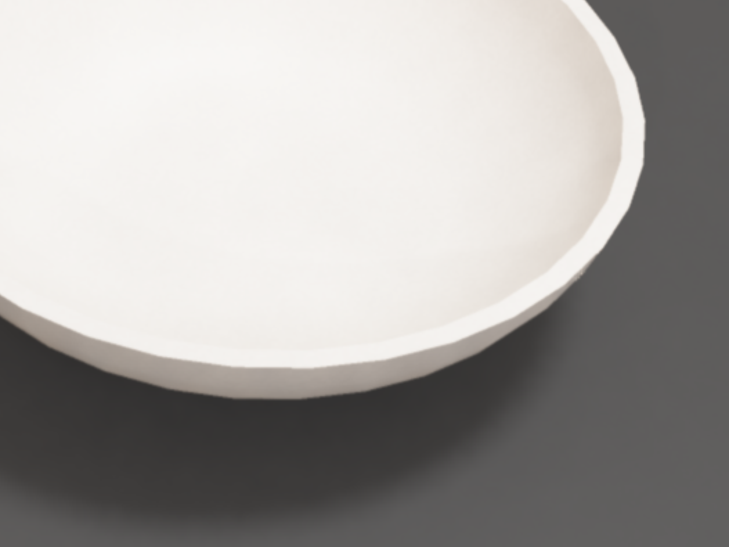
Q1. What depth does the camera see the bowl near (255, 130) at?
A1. 361 millimetres or so.

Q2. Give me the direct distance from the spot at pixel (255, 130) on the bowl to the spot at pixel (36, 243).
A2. approx 43 millimetres

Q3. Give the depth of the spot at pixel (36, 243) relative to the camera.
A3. 337 millimetres from the camera.

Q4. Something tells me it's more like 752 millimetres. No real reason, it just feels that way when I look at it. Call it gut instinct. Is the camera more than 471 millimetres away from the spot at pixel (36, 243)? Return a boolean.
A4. False

